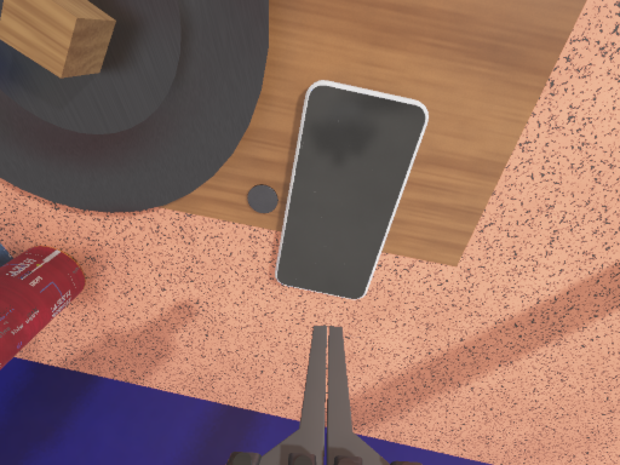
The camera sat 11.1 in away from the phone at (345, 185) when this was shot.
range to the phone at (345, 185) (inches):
11.1
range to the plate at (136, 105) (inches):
10.6
